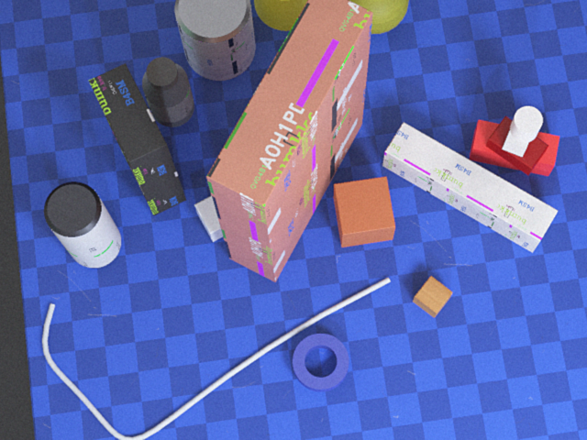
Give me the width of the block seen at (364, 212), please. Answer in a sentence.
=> The width across the block seen at (364, 212) works out to 0.054 m.
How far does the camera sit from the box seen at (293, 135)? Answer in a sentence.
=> The distance between the lens and the box seen at (293, 135) is 1.07 m.
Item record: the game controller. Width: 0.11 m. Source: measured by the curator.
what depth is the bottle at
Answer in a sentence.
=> The bottle sits 1.296 m from the camera.
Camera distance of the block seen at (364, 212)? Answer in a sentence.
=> The camera is separated from the block seen at (364, 212) by 1.297 m.
